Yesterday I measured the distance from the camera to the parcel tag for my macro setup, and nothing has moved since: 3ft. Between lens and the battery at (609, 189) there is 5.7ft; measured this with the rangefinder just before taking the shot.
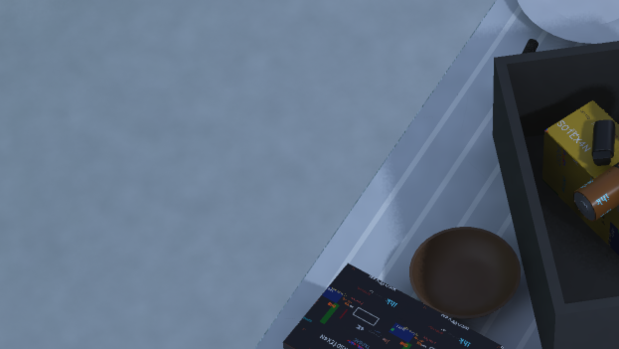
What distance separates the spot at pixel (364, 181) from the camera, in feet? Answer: 8.3ft.
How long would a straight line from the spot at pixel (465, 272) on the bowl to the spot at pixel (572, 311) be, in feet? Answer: 0.5ft.
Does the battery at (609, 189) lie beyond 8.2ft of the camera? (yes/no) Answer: No.
